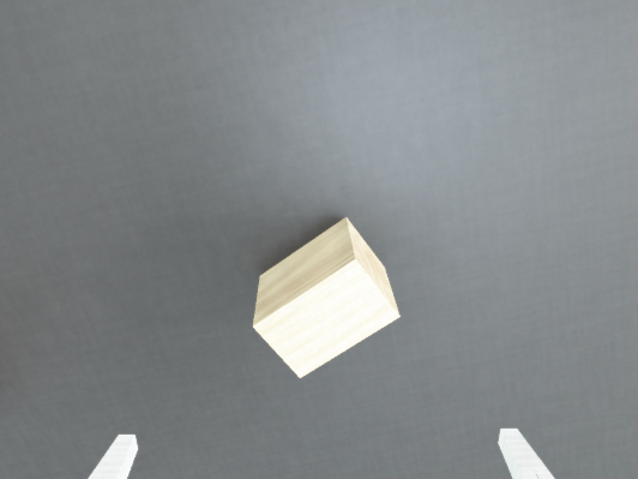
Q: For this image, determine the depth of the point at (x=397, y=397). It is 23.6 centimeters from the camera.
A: Depth: 23.6 centimeters.
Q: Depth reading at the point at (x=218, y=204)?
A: 19.9 centimeters.
